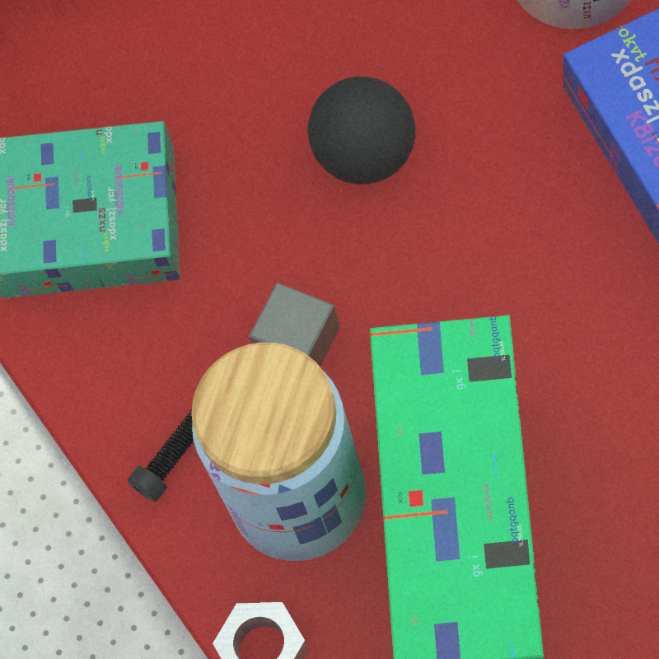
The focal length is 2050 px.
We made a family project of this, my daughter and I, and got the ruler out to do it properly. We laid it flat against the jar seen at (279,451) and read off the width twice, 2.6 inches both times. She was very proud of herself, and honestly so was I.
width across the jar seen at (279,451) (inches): 2.6
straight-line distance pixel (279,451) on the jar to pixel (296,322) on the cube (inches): 5.9
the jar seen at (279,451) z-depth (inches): 35.9
